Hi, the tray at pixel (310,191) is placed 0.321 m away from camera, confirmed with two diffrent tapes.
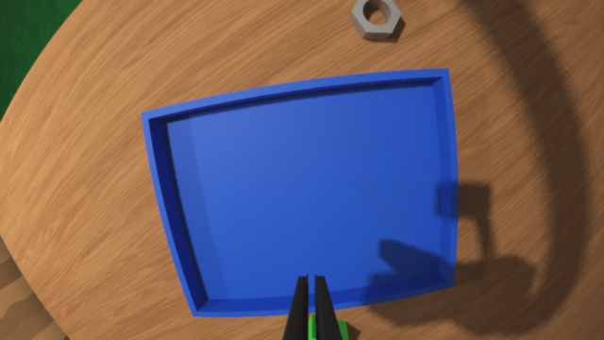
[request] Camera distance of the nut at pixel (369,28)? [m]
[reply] roughly 0.268 m
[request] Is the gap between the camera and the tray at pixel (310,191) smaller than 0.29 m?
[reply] no
